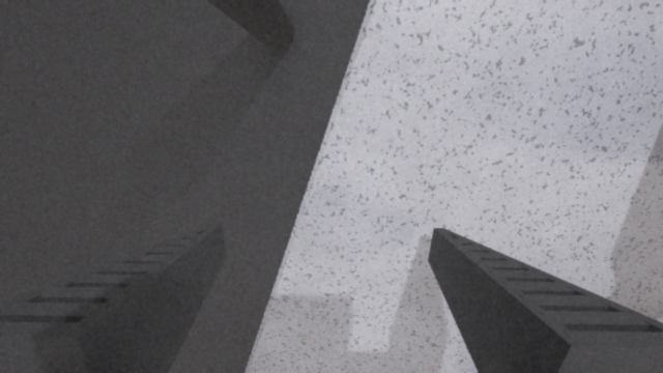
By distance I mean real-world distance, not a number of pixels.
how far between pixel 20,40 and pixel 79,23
approximately 18.3 cm
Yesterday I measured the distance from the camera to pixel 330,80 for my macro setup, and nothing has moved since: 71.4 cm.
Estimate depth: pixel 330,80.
71.4 cm
